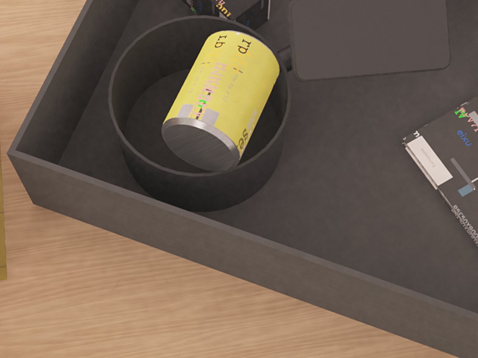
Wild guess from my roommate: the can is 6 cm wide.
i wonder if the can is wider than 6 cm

Yes

